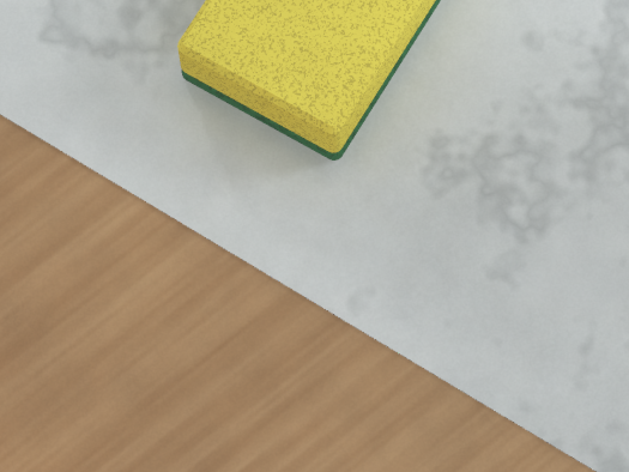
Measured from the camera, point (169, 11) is 1.35 metres away.
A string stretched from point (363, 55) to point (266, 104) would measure 0.03 metres.
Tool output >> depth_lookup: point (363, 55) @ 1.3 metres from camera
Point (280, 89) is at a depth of 1.3 metres.
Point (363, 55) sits 1.3 metres from the camera.
